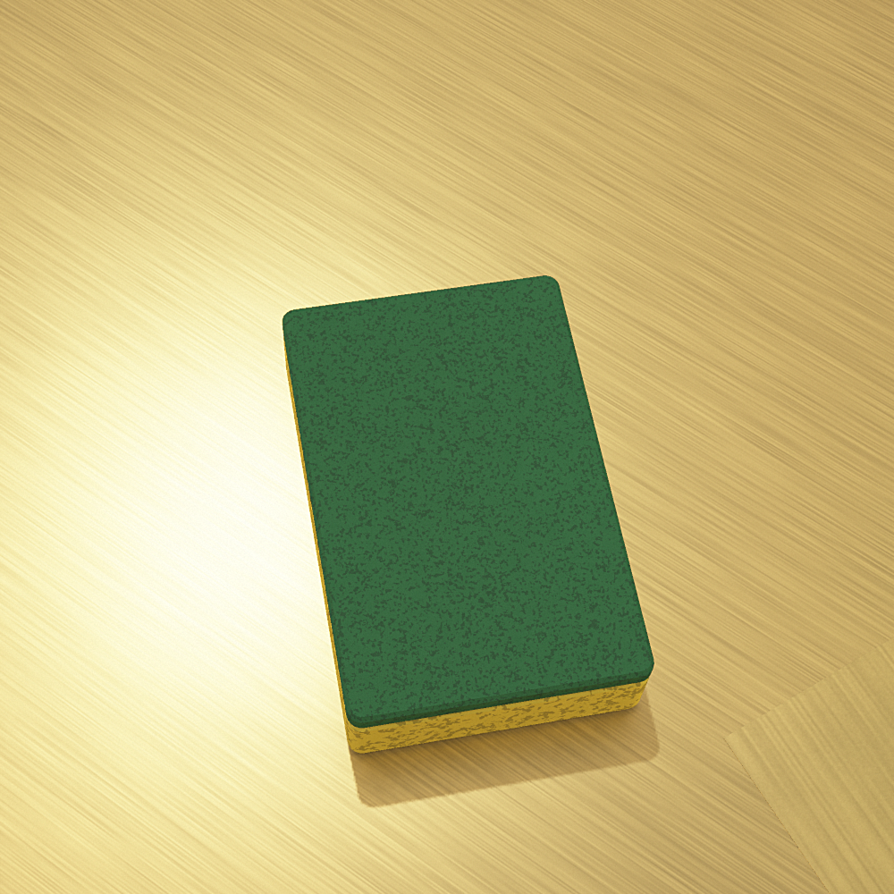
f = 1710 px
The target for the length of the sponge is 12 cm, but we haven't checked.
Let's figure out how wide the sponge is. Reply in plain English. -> The true width of the sponge is 7.4 cm.
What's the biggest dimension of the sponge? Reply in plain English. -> The overall length of the sponge works out to 11.6 cm.
